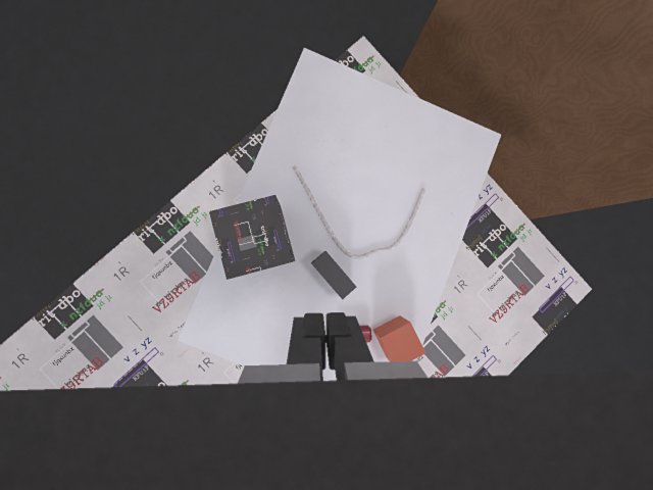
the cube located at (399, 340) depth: 14.7 inches
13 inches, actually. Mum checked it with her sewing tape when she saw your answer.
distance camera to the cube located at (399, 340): 13 inches
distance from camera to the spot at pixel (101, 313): 13.7 inches
